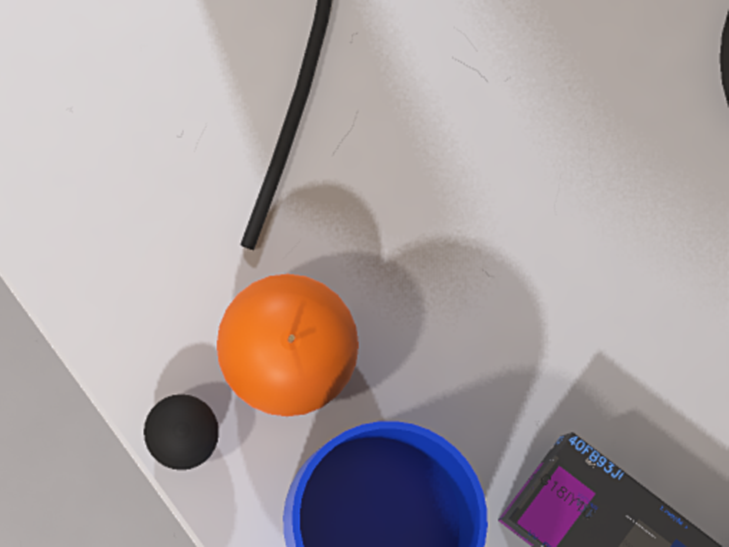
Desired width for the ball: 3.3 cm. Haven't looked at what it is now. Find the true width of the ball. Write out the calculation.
Distance from the camera ~ 116.7 cm
Opposite edges: (155, 405), (207, 457)
Apparent size = sqrt((207 - 155)**2 + (457 - 405)**2) = 74 px
Focal length ~ 2770 px
Real size = distance from the camera * apparent size / focal length = 116.7 * 74 / 2770 = 3.1 cm
